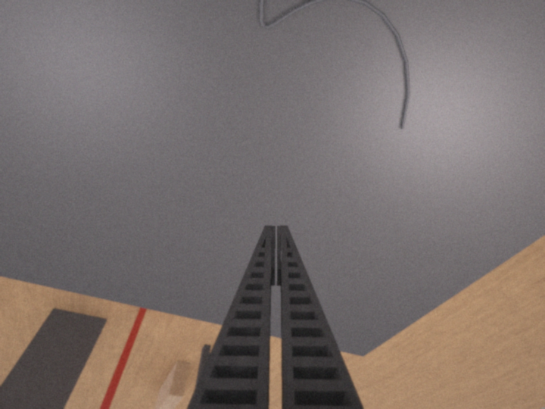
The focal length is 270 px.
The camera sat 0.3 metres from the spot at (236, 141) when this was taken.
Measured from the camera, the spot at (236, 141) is 0.3 metres away.
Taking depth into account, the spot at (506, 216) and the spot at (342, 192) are 0.24 metres apart.
